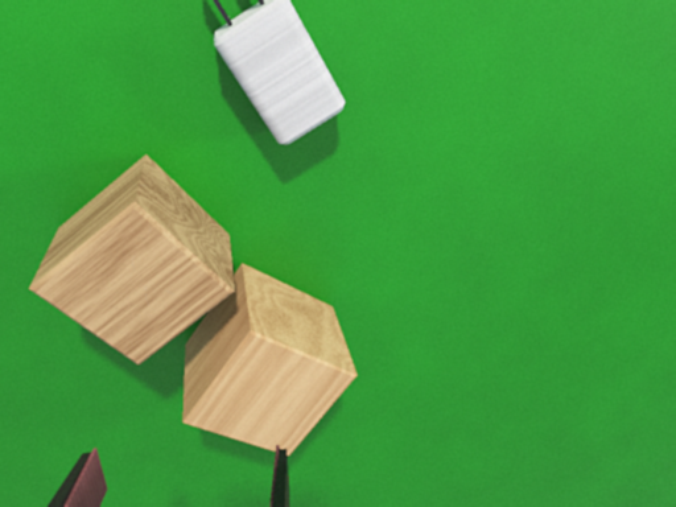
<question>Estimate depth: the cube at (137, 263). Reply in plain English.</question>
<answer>Depth: 179 mm.</answer>
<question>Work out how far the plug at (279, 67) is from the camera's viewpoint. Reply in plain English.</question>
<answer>Looks like 183 mm.</answer>
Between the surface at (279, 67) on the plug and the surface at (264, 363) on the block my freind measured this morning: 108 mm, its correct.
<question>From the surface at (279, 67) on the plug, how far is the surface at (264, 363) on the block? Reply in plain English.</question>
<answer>According to the information above, 108 mm.</answer>
